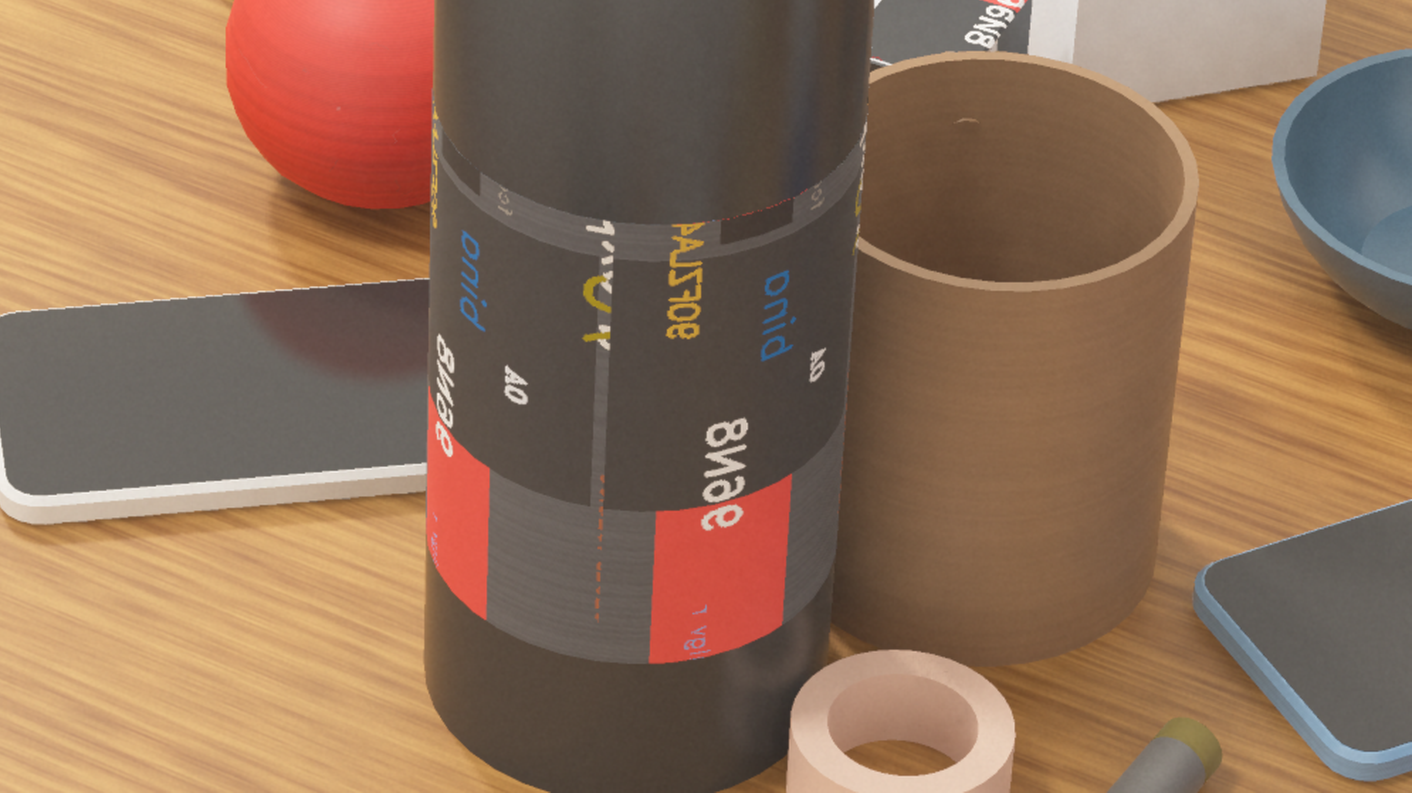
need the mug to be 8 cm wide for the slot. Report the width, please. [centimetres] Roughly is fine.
7 cm
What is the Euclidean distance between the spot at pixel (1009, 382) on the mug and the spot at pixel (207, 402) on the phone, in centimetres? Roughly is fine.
20 cm
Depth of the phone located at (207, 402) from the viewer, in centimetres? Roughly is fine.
134 cm
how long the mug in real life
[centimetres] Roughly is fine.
13 cm
